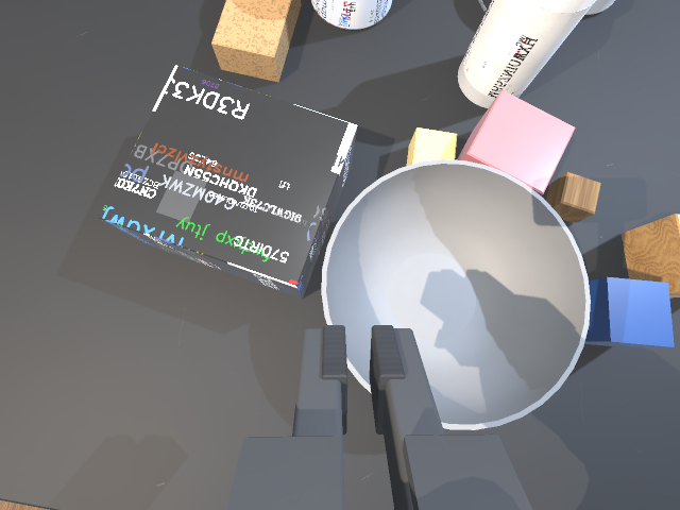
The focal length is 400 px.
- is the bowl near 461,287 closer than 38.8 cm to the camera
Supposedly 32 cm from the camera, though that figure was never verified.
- Yes.
